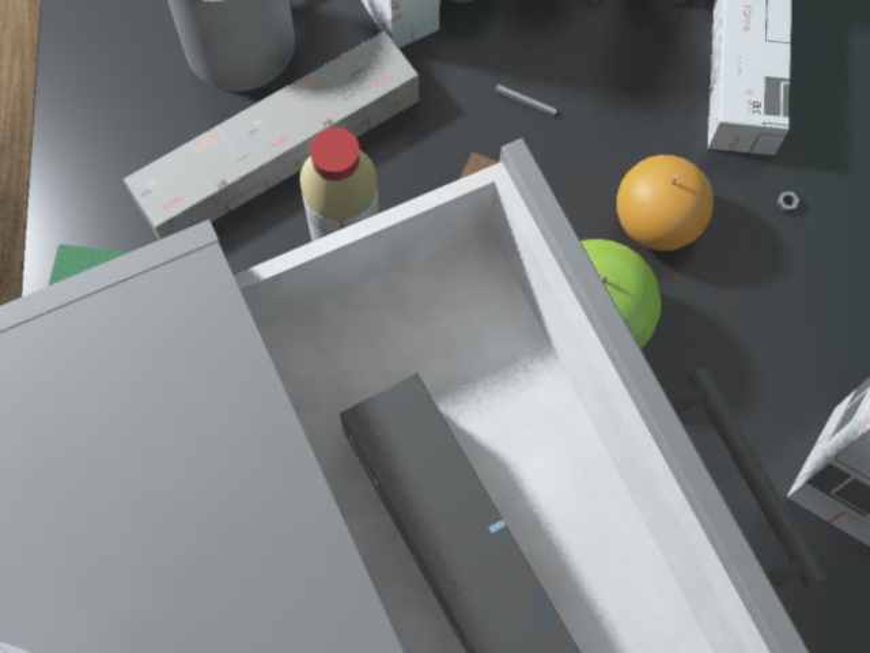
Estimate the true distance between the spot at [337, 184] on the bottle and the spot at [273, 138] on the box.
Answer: 113 millimetres
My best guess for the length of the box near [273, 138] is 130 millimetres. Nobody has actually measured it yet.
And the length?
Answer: 214 millimetres
